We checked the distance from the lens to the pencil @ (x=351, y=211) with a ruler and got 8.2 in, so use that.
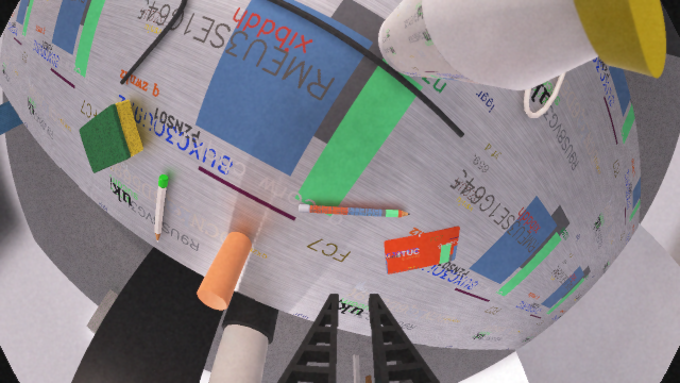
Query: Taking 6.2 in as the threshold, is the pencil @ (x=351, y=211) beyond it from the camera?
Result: Yes
